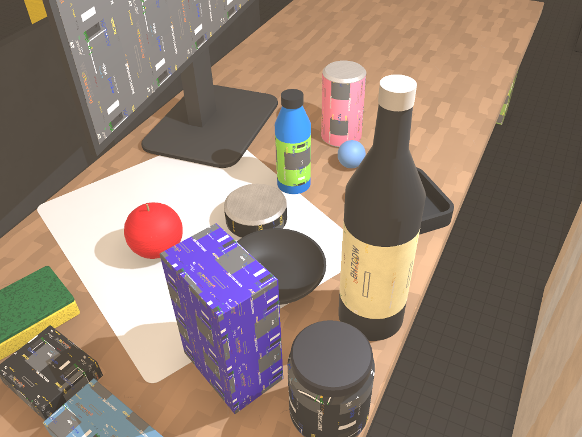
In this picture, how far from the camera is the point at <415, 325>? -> About 1761mm
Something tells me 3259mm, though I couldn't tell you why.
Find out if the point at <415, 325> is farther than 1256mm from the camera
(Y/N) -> Y
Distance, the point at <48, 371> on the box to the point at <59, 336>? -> About 45mm
